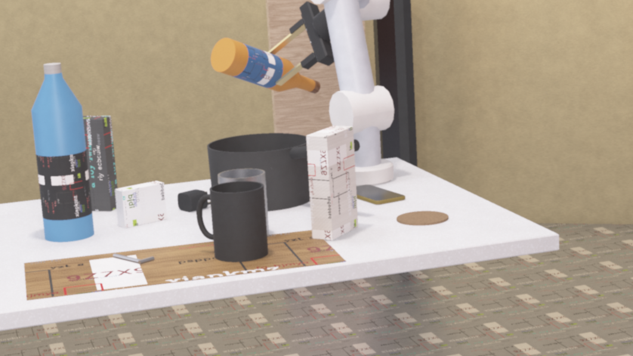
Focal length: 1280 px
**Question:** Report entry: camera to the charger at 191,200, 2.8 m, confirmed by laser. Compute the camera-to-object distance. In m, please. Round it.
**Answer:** 2.8 m, as you mentioned.

